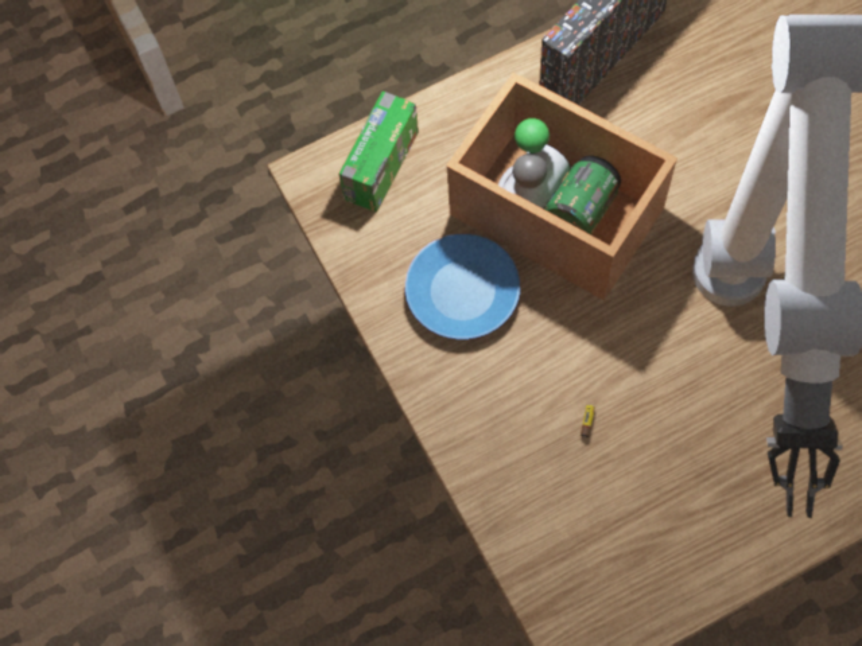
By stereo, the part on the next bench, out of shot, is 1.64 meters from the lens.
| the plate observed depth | 2.2 meters |
